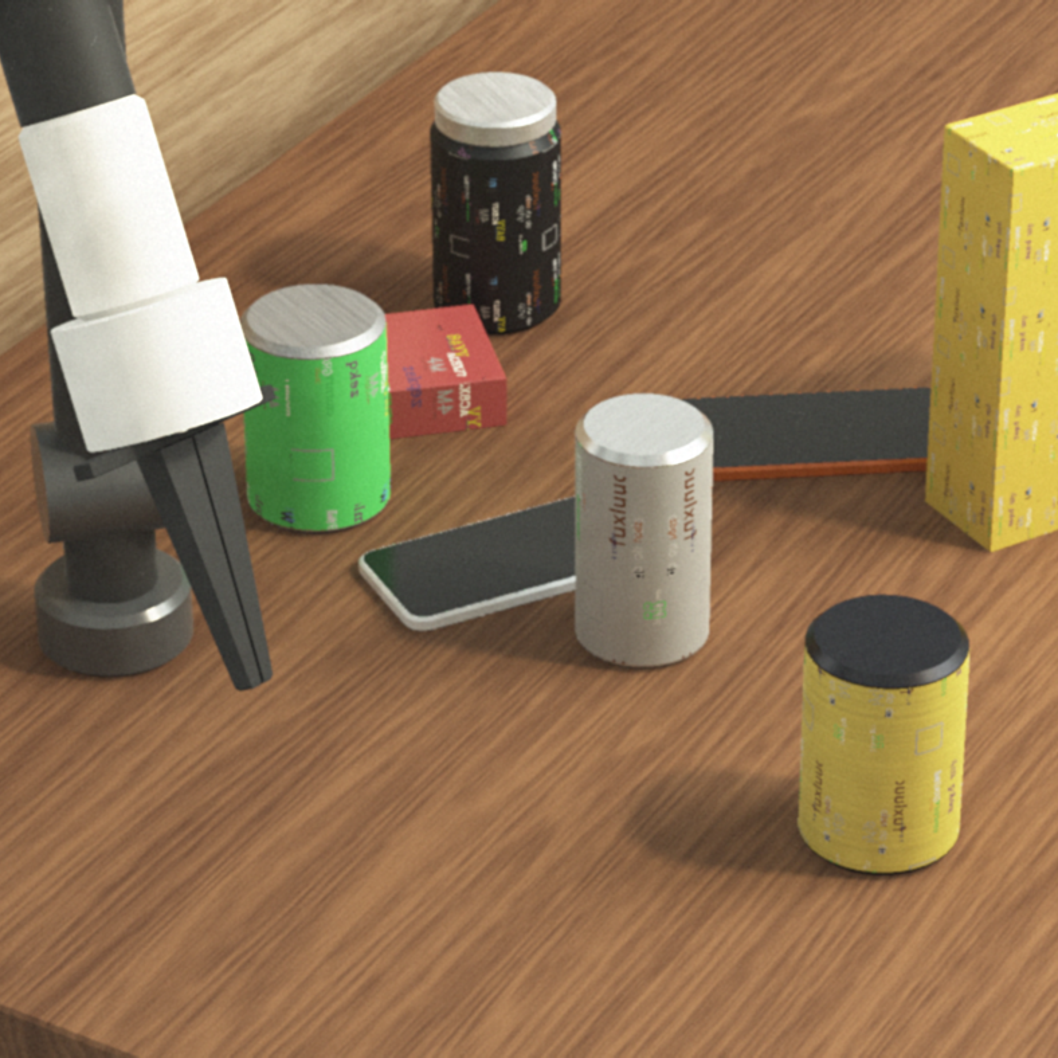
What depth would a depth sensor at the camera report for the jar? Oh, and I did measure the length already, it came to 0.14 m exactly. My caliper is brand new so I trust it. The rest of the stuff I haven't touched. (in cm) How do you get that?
Real span = 14.0 cm, as given
Edge pixels: (495, 73), (495, 333)
Span in pixels = 333 − 73 = 260 px
Focal length ≈ 4230 px
Distance = focal length × real span ÷ span in pixels = 4230 × 14.0 ÷ 260 = 227.8 cm
